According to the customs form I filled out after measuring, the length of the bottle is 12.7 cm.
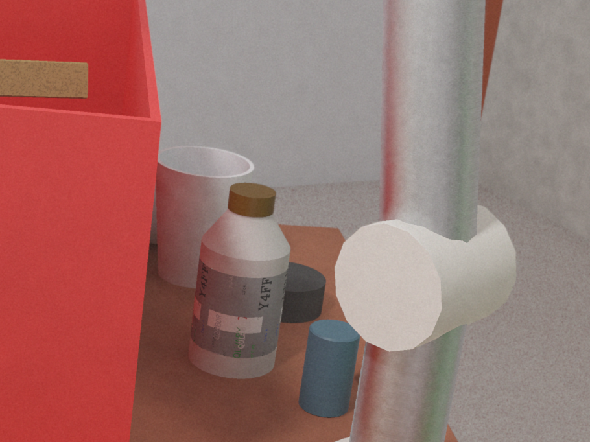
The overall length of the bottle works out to 12.7 cm.
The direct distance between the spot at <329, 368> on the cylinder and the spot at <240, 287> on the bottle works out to 7.8 cm.
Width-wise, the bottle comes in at 5.7 cm.
